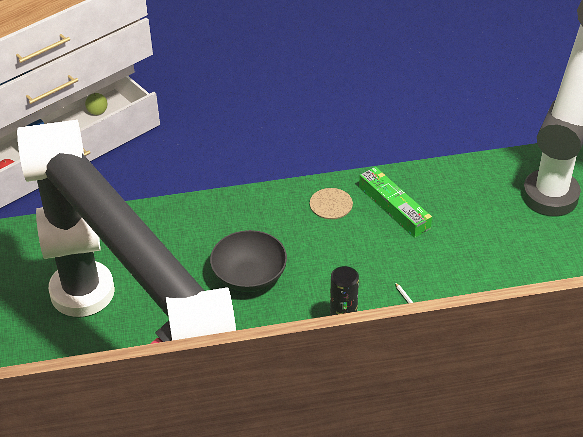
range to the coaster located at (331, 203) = 2.42 m
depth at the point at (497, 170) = 2.49 m
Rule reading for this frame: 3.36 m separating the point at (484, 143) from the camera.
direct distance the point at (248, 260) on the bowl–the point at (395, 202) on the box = 0.32 m
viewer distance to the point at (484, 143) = 3.36 m
